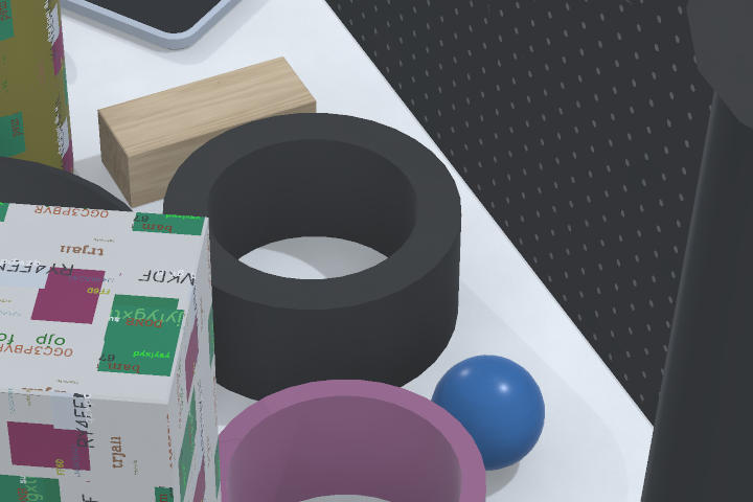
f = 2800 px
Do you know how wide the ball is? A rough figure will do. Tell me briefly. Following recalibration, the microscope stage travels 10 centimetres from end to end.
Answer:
The width of the ball is 4 centimetres.
